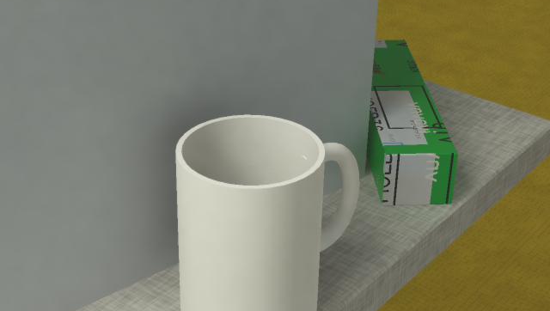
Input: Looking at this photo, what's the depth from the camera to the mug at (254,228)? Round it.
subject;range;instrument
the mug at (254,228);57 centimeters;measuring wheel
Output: That's 57 centimeters.
